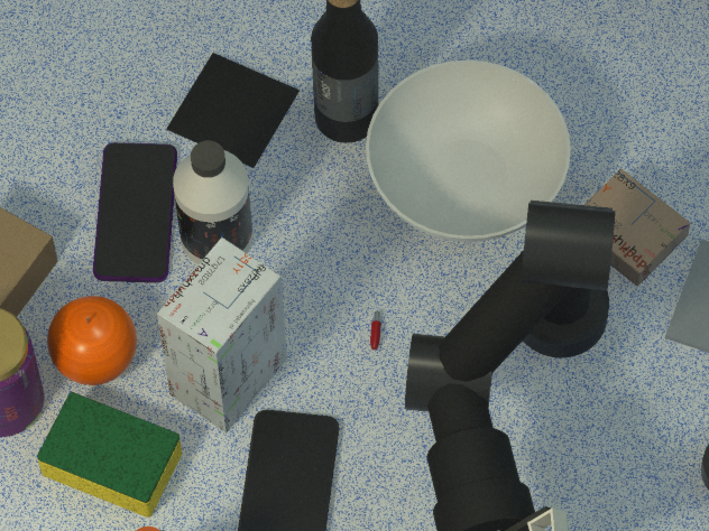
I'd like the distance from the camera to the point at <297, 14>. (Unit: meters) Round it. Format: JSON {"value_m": 2.9}
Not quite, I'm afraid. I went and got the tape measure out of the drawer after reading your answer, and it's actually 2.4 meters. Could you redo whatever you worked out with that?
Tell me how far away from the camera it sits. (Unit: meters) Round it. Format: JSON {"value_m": 2.4}
